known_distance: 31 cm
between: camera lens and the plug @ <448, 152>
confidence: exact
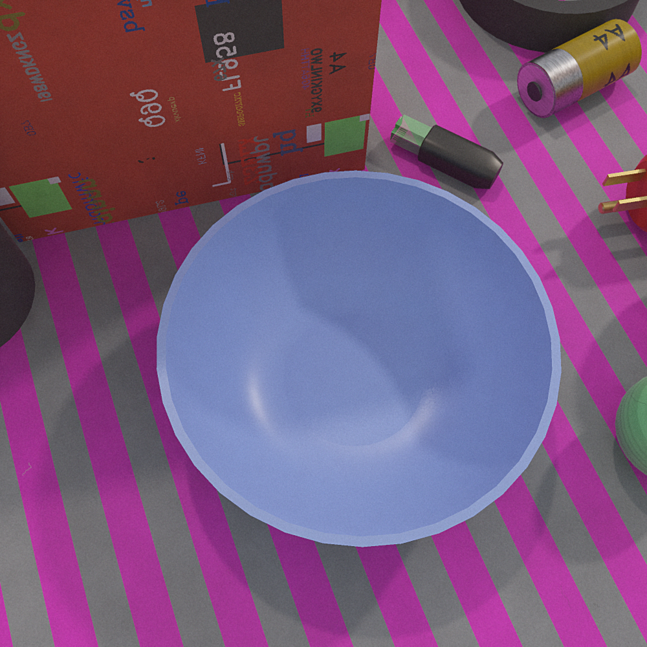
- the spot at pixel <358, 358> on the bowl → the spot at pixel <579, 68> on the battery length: 16.2 cm
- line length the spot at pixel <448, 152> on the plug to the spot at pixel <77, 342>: 17.2 cm
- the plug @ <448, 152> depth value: 31 cm
